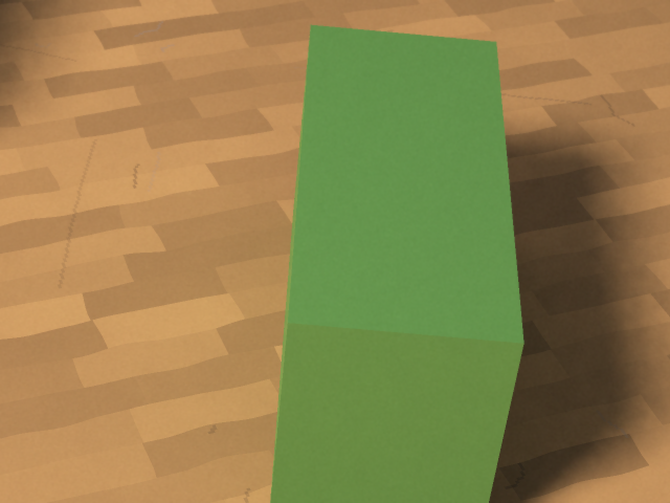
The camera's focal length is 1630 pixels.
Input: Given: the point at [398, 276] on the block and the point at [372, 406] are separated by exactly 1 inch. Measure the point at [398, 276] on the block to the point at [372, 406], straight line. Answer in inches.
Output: 1 inch
